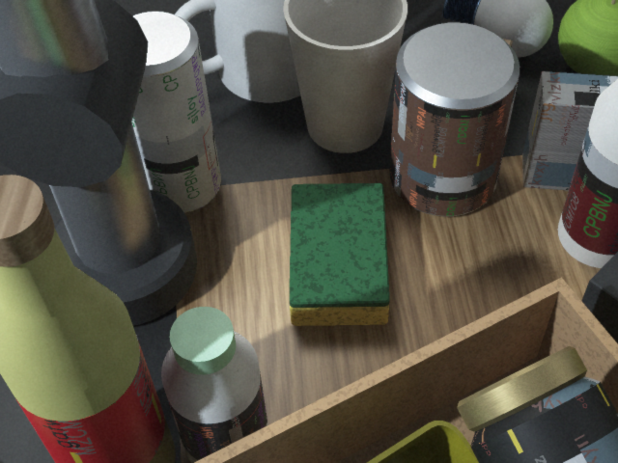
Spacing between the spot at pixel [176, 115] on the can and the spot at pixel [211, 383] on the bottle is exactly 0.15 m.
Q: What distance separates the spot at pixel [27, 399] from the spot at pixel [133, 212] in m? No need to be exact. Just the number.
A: 0.13
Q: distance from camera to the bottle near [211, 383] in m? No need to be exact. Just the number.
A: 0.38
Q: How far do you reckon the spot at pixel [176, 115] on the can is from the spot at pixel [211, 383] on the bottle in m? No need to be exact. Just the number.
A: 0.15
